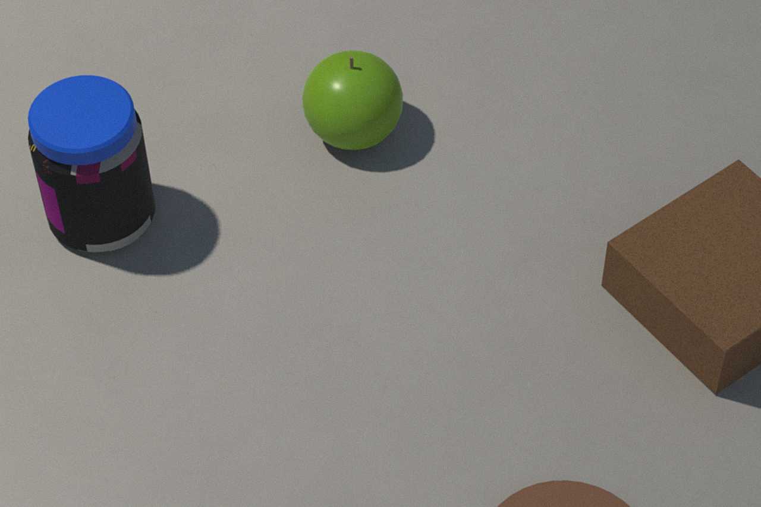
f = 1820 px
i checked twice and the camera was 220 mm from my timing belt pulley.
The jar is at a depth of 1117 mm.
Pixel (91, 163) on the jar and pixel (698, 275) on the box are 379 mm apart.
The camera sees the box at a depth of 1113 mm.
